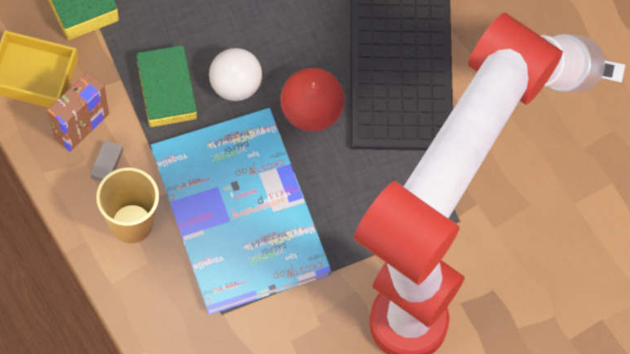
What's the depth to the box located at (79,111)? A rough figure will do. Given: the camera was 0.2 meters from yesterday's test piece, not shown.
Its depth is about 2.4 meters.
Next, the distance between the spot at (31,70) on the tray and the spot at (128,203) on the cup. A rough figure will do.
Roughly 0.2 meters in a straight line.
